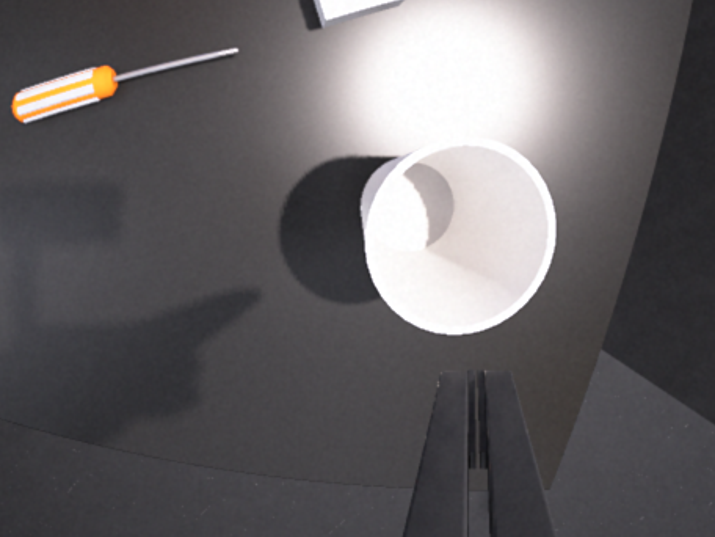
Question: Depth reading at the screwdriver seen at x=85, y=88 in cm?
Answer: 24.1 cm

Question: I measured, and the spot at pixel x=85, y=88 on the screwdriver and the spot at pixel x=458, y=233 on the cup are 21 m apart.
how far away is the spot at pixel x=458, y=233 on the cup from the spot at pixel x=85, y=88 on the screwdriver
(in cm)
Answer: I think there's been a mix-up: it looks like 21.4 cm, not 21 m.

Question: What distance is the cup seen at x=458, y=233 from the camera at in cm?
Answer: 28.6 cm

